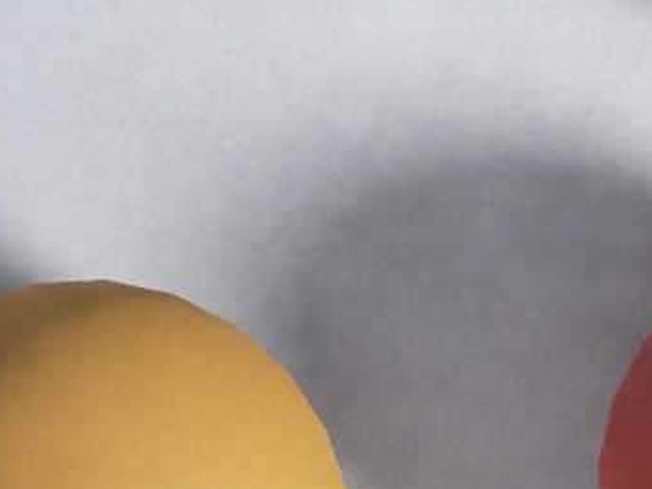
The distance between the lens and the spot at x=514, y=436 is 59 cm.
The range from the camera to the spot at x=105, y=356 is 52 cm.
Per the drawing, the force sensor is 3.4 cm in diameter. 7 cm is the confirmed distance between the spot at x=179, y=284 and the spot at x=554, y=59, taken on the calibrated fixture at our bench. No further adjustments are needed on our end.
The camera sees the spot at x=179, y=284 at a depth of 57 cm.
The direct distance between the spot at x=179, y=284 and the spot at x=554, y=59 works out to 7 cm.
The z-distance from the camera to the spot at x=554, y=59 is 57 cm.
